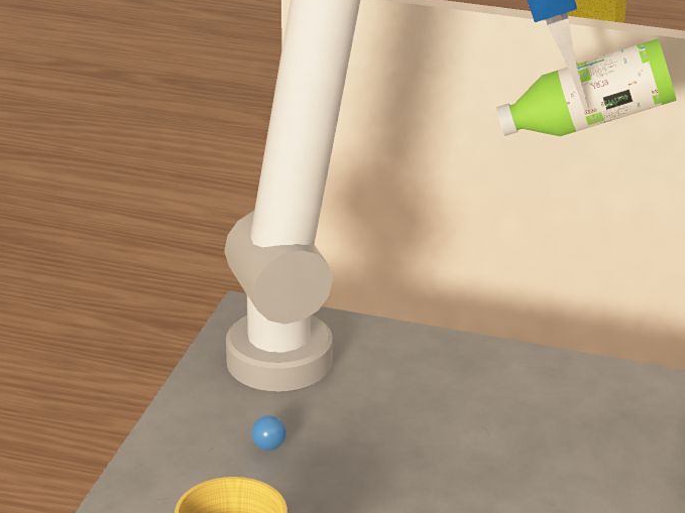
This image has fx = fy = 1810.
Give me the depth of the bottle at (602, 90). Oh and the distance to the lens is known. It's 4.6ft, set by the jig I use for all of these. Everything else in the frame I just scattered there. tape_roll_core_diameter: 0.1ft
4.6ft
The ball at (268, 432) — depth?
4.4ft
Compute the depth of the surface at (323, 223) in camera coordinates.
5.6ft
